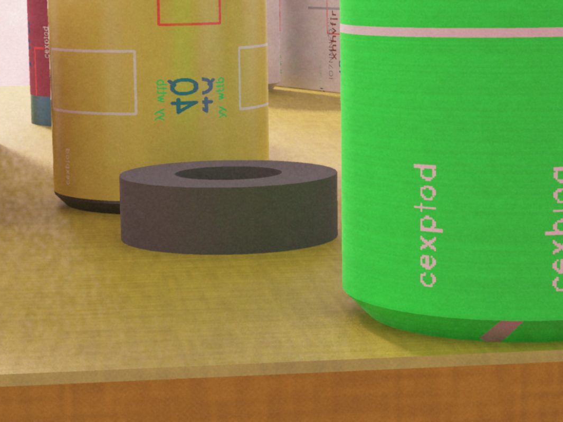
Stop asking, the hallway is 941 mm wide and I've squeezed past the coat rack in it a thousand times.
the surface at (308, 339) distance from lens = 359 mm
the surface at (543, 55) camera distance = 338 mm
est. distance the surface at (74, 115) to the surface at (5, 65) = 2639 mm
